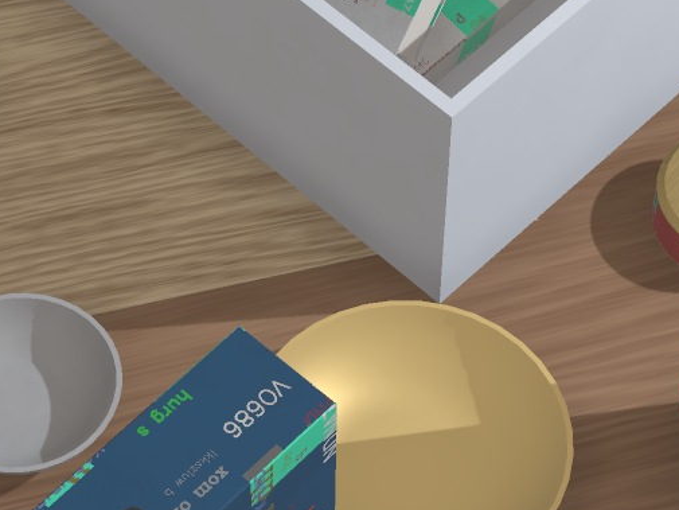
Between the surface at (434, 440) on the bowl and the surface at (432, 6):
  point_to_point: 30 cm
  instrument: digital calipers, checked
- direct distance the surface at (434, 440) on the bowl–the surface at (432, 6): 30 cm
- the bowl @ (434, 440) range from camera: 210 cm
